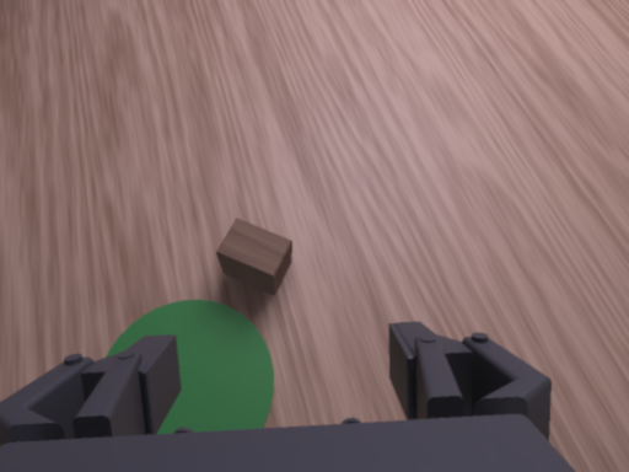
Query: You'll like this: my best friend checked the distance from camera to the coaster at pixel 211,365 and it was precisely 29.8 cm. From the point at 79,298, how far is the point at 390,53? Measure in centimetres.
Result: Roughly 38.8 cm
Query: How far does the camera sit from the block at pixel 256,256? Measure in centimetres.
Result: Roughly 29.8 cm
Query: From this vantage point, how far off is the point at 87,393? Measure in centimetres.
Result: Roughly 14.4 cm
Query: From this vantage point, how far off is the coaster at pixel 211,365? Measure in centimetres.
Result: 29.8 cm
